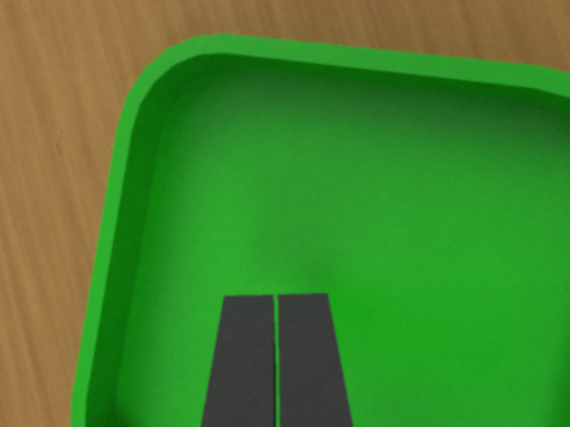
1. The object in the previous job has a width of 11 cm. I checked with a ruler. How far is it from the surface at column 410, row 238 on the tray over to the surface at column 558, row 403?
roughly 5 cm
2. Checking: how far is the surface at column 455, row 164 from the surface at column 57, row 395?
roughly 13.6 cm
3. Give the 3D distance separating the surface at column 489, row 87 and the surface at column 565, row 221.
roughly 3.5 cm
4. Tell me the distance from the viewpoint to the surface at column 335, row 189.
roughly 16 cm
